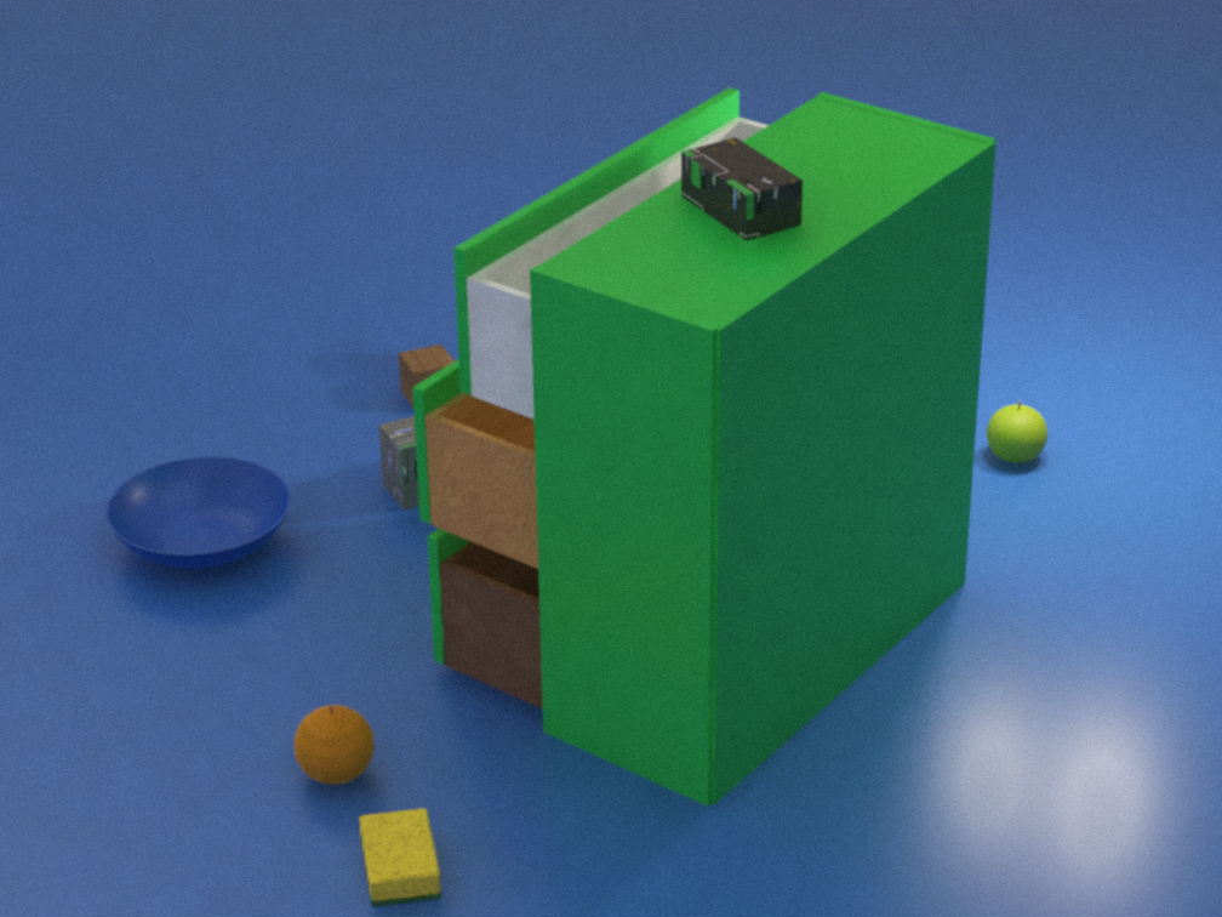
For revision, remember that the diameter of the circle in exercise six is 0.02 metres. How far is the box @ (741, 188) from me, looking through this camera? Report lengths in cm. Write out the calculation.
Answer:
Real size ≈ 12.2 cm
Opposite edges: (683, 151), (798, 226)
Size in the image = √((798 − 683)² + (226 − 151)²) = 137 px
Focal length ≈ 2680 px
Depth = focal length × real size ÷ size in the image = 2680 × 12.2 ÷ 137 = 238.7 cm
